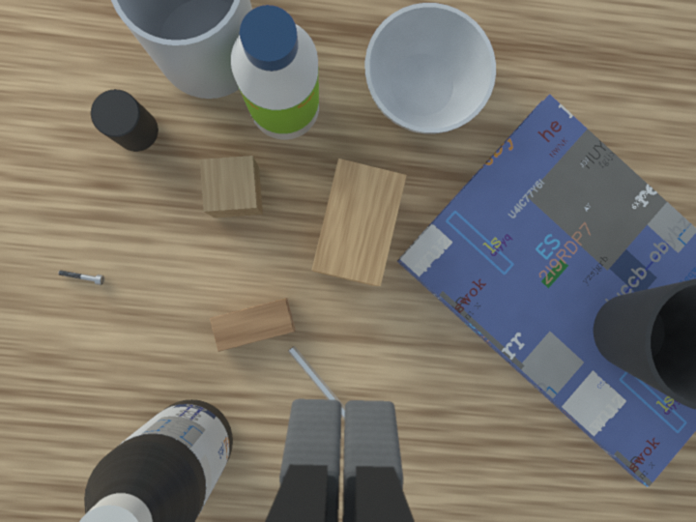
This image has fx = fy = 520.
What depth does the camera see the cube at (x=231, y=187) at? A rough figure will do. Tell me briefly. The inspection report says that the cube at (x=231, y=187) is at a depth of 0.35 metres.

No need to estimate: it's 0.35 metres.

